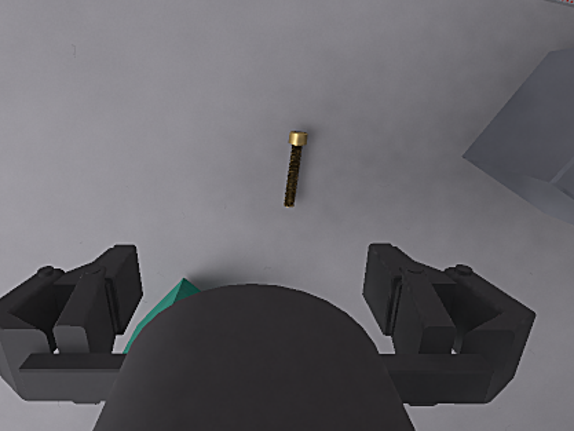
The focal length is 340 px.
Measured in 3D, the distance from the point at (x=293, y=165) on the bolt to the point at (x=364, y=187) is 42 millimeters.
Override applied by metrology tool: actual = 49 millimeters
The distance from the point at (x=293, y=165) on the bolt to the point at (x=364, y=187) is 49 millimeters.
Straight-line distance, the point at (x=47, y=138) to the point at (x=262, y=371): 215 millimeters.
